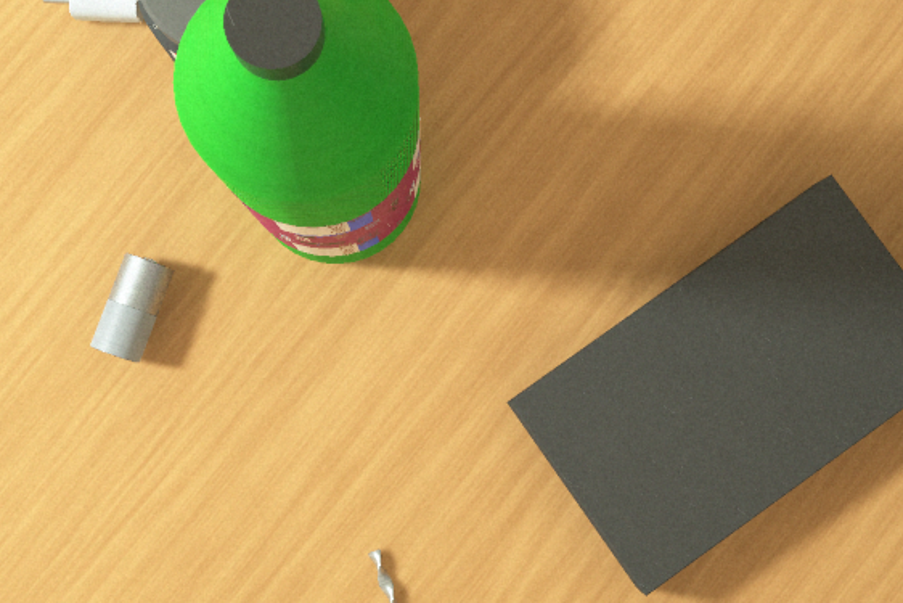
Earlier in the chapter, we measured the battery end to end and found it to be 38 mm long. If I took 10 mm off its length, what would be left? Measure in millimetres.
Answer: That comes to 28 mm.
